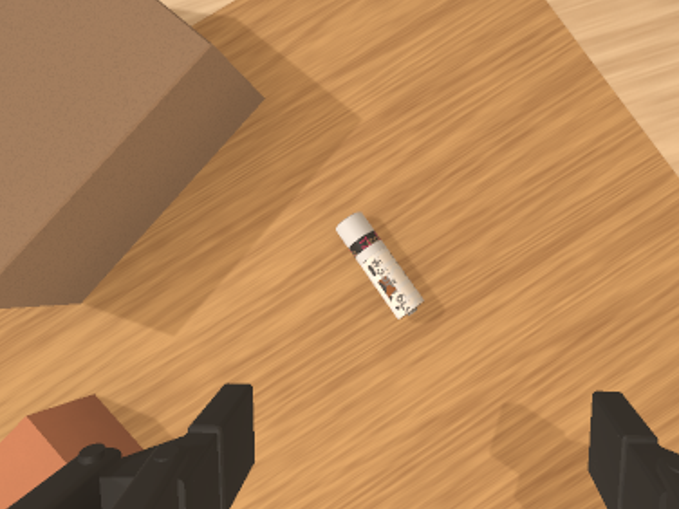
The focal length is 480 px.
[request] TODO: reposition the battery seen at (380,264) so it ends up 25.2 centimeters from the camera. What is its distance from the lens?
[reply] ~21.1 centimeters.
